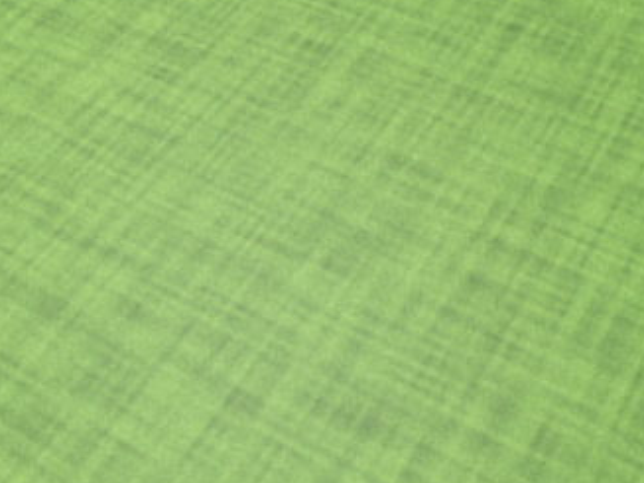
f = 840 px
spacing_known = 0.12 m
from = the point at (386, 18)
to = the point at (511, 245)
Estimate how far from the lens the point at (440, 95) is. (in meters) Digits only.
0.31

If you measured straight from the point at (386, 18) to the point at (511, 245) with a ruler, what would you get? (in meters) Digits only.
0.12

